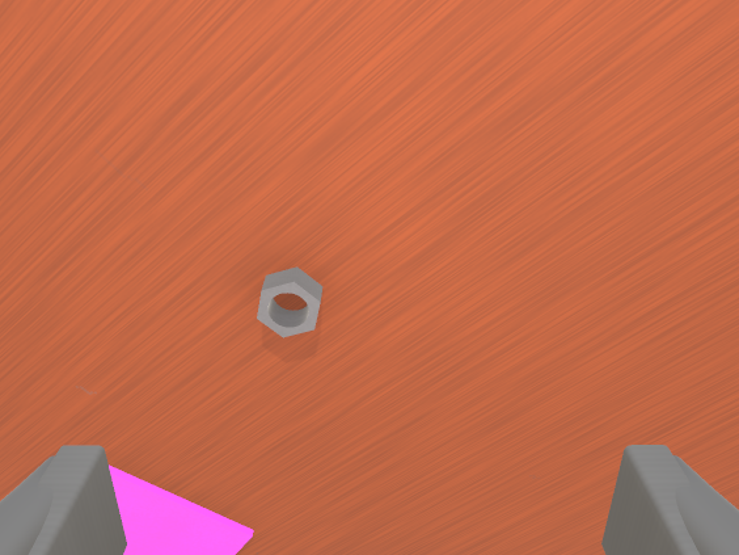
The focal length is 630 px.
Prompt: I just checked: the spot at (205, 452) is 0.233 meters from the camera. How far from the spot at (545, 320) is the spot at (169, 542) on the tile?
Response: 0.175 meters

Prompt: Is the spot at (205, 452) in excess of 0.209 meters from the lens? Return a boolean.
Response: true

